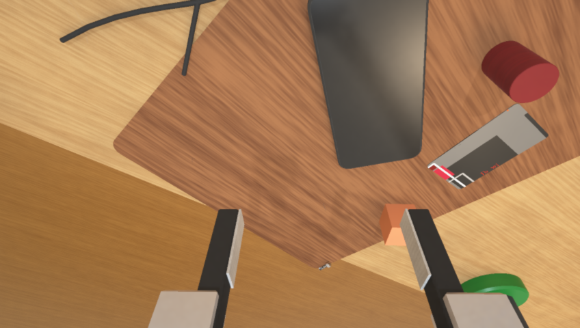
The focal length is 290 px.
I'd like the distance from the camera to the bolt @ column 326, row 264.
It's 395 mm away.
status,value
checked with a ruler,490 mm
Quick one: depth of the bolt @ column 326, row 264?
It's 490 mm away.
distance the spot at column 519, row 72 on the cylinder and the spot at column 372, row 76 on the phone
I get 109 mm.
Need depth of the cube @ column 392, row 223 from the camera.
It's 370 mm away.
